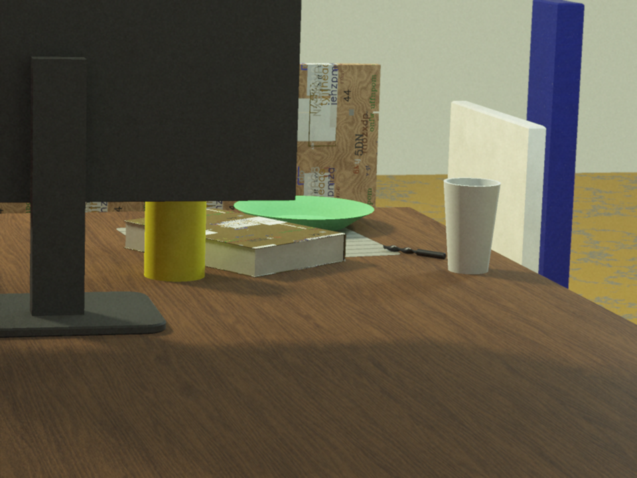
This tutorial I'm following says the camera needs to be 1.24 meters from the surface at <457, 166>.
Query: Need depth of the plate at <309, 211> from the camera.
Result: 2.71 meters
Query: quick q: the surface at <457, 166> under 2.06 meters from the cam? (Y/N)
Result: N
